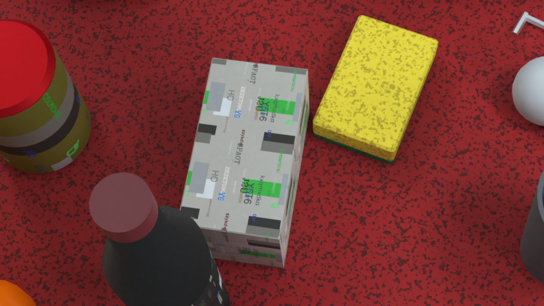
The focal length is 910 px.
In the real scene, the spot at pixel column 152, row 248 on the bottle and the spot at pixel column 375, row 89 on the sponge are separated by 268 mm, point to point.
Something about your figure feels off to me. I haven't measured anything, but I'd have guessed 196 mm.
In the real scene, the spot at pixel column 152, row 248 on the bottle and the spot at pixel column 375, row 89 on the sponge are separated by 268 mm, point to point.
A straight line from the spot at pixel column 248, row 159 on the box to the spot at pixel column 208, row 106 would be 48 mm long.
